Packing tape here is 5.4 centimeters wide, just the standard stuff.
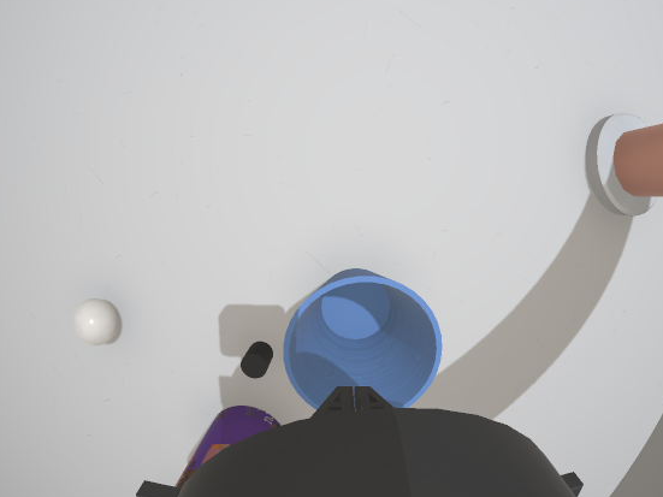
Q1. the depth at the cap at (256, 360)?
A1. around 25.5 centimeters

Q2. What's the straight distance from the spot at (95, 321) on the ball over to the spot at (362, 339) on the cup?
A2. around 21 centimeters

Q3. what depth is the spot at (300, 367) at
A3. around 19.5 centimeters

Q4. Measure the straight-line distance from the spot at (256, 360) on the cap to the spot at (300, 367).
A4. around 7.1 centimeters

